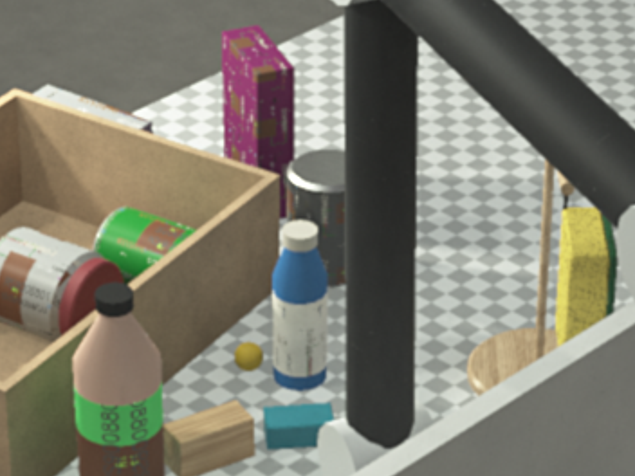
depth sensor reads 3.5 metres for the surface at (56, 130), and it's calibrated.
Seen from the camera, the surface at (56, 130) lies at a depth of 3.5 metres.
